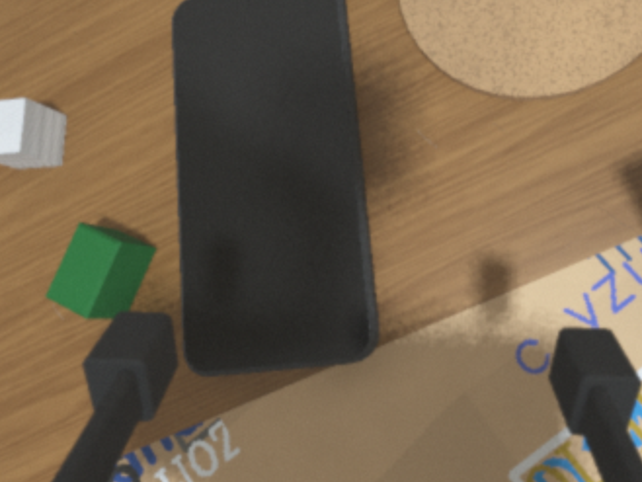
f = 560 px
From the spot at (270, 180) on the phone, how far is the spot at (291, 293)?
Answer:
4 cm
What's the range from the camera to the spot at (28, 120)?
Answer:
22.3 cm
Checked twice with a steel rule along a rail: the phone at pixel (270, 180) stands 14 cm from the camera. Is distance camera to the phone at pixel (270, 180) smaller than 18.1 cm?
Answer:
yes
